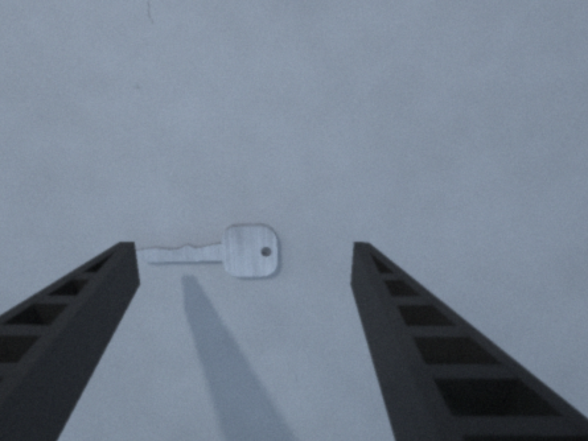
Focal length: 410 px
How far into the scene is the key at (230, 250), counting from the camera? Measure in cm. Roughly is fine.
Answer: 15 cm.
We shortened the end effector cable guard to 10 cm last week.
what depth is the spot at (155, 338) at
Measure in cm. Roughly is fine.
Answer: 17 cm.
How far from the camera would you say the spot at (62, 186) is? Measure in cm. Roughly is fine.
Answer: 14 cm.
